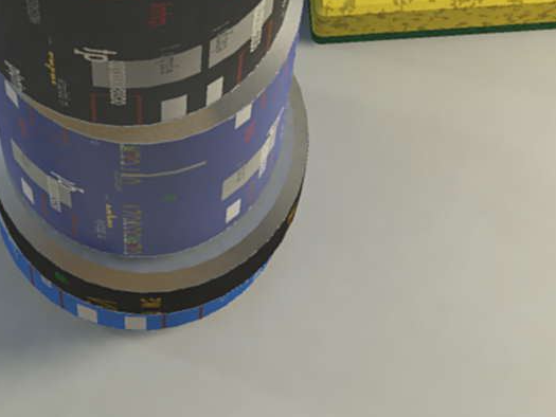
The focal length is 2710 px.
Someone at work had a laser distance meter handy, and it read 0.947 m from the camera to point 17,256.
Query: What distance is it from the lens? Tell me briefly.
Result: It's 0.947 m away.
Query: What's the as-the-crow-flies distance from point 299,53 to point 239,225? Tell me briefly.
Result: It comes to 0.128 m.
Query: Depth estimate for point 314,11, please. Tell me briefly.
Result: It's 0.978 m away.
